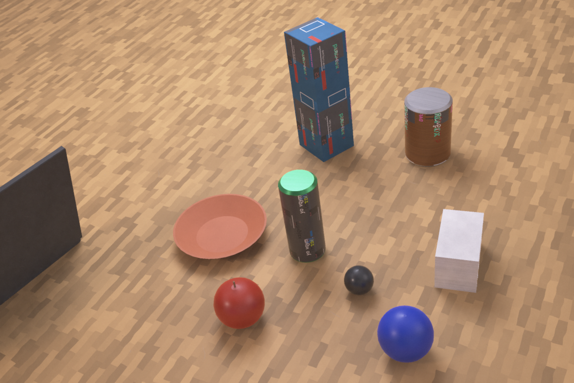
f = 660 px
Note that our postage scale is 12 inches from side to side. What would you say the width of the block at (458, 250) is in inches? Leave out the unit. 2.1
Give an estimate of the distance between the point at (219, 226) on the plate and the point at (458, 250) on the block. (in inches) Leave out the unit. 14.6
